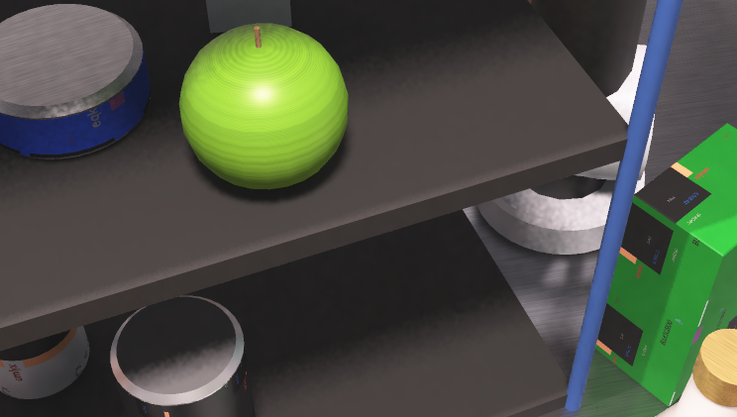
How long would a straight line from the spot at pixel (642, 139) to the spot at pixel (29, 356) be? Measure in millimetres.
391

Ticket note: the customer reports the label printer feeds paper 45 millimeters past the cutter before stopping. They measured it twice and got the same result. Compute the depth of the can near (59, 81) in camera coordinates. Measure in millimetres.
527

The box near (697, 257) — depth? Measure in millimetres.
632

